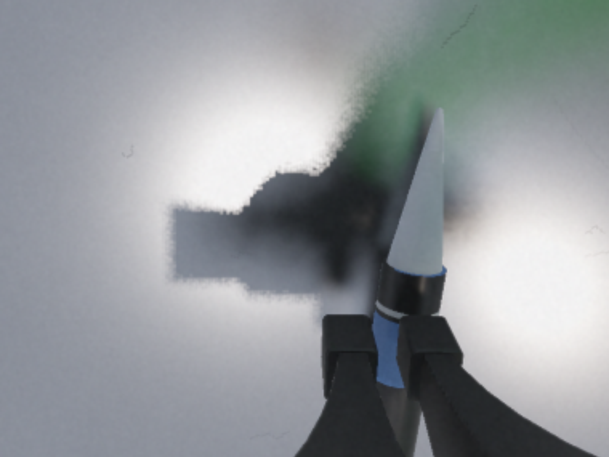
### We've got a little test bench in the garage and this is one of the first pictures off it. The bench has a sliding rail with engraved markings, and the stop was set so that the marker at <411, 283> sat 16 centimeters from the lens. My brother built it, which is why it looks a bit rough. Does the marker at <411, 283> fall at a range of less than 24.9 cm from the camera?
Yes.

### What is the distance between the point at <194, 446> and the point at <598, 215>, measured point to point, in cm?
Approximately 14.3 cm.

